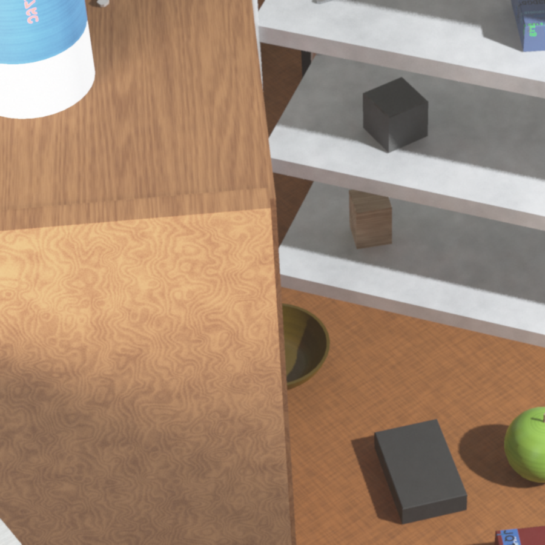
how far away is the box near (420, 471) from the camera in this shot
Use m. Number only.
1.62

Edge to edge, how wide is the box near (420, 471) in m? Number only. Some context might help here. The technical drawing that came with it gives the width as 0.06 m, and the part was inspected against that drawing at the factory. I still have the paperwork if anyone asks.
0.06

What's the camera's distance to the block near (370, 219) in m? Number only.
1.73

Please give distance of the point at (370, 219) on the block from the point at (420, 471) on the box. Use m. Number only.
0.28

